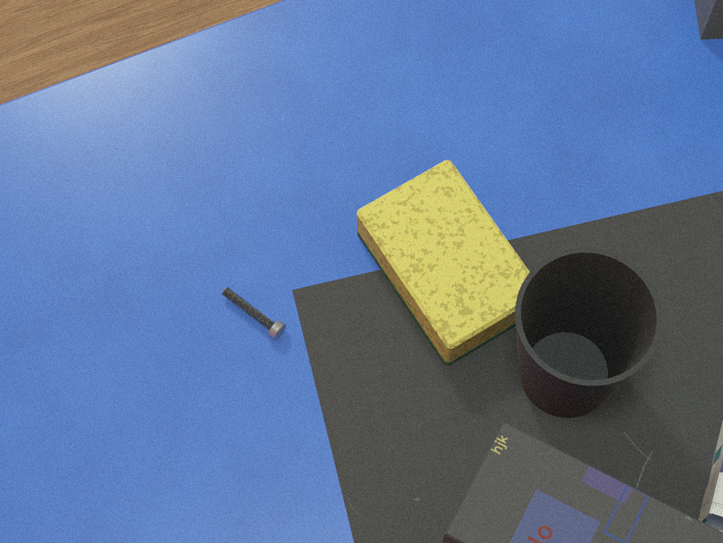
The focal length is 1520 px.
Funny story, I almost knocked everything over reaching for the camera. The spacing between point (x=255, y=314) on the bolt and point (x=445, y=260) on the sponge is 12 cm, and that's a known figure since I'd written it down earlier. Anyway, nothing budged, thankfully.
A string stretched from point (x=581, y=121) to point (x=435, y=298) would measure 17.1 cm.
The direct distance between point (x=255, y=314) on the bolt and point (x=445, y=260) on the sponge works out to 12 cm.
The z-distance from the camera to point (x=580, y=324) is 91.4 cm.
